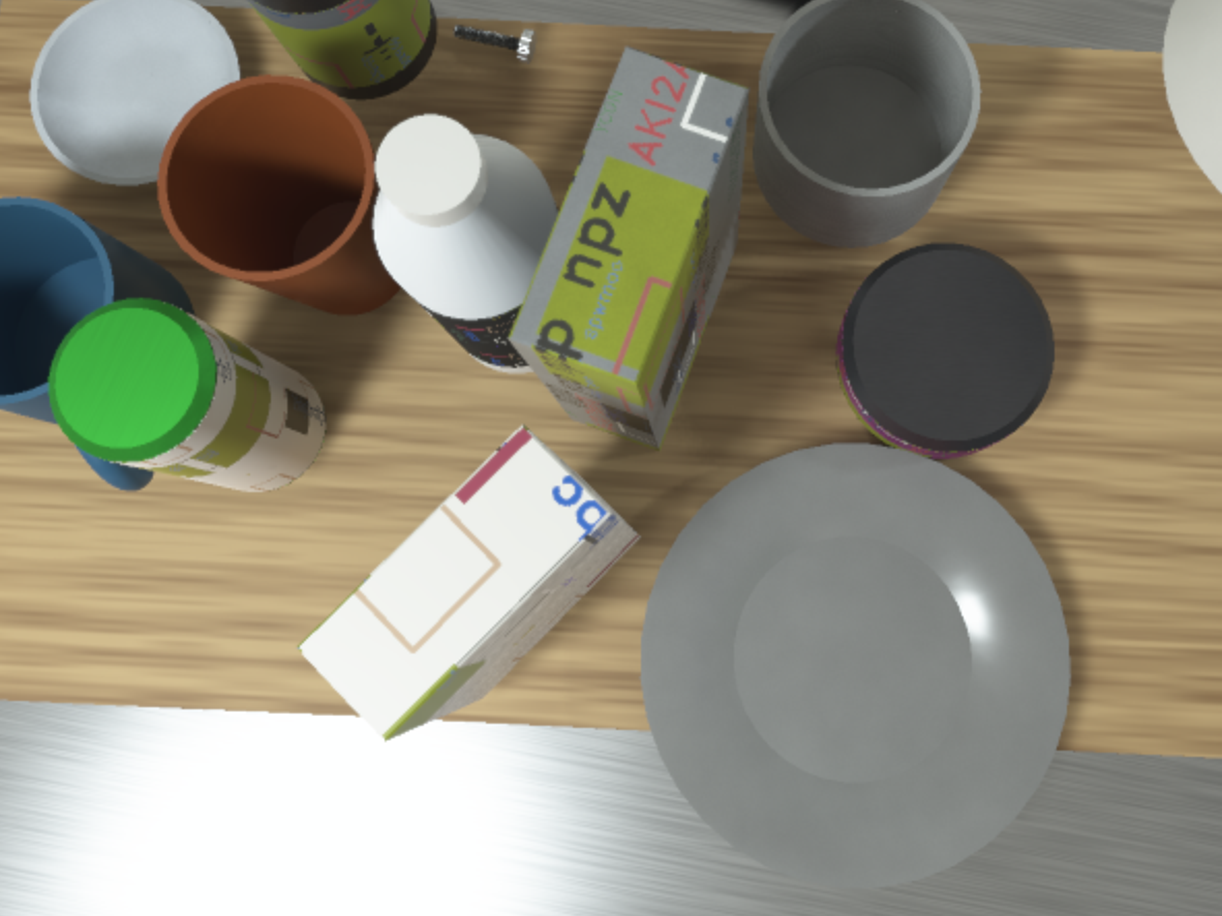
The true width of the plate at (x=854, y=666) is 168 millimeters.
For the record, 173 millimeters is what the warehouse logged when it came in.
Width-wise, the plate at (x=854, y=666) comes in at 173 millimeters.
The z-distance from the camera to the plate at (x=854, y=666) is 553 millimeters.
